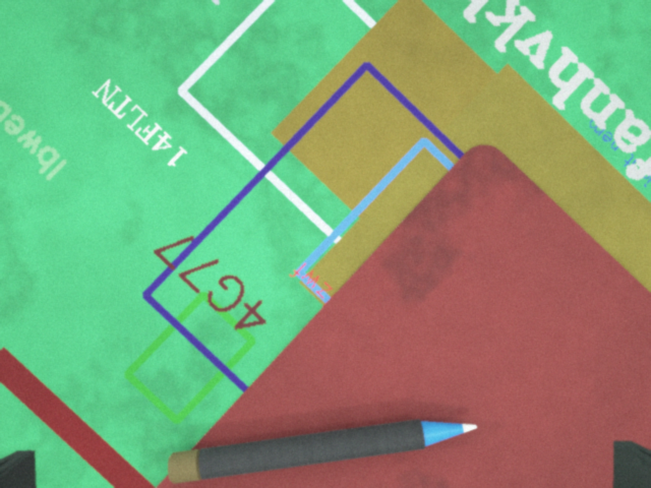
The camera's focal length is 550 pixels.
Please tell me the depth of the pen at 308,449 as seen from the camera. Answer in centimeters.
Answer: 19.3 cm
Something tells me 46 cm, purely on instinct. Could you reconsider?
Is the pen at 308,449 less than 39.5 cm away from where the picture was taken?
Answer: yes
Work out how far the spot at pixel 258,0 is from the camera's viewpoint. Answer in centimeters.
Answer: 20.4 cm
